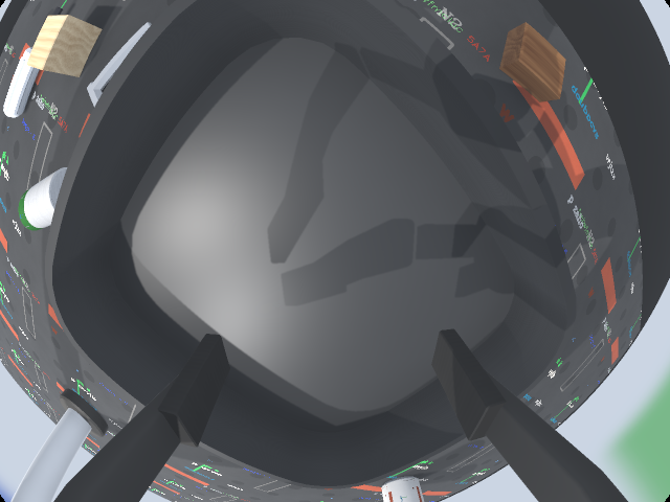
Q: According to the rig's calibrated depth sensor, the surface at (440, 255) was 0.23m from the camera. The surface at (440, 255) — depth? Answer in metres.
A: 0.23m
